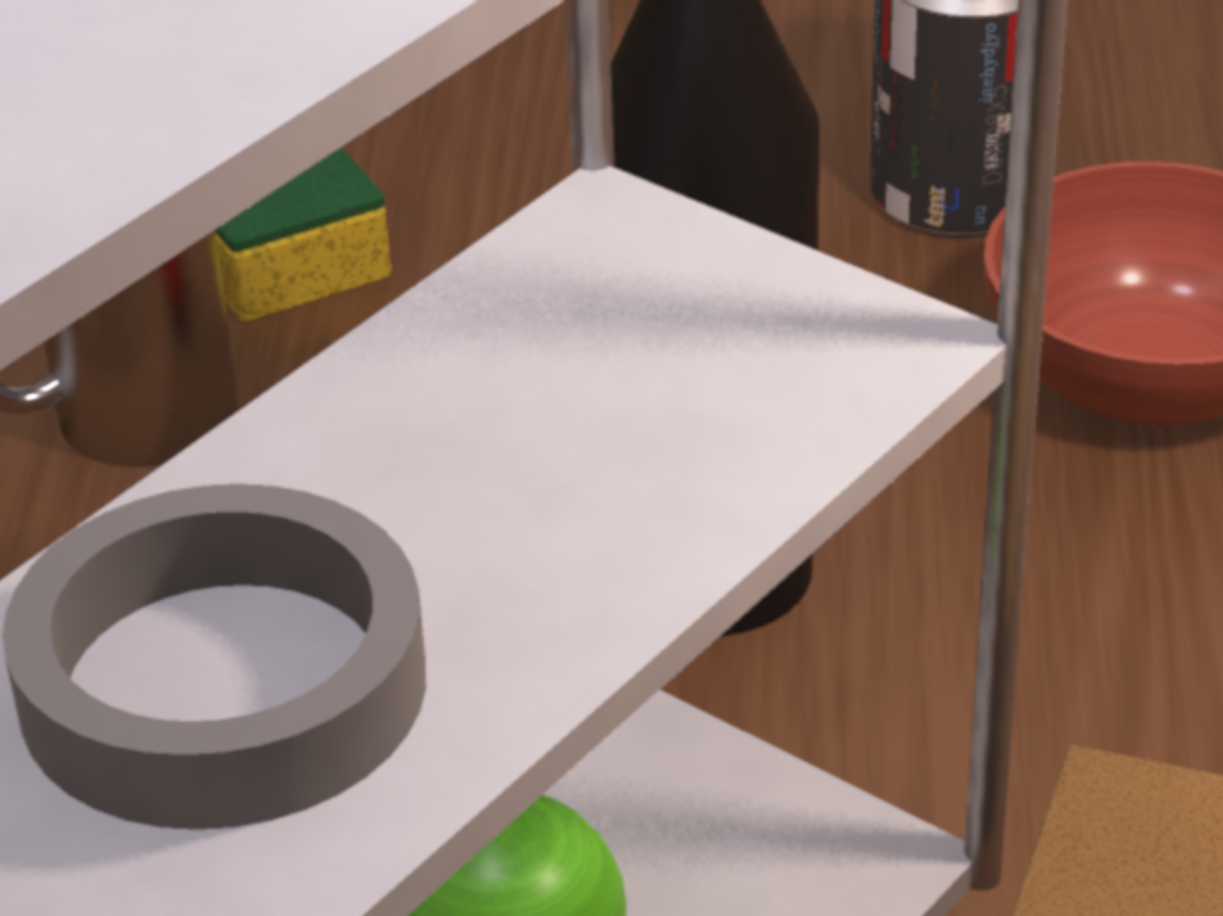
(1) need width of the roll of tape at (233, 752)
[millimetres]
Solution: 95 mm
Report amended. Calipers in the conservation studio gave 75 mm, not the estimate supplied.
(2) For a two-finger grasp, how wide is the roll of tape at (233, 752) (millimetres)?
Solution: 75 mm
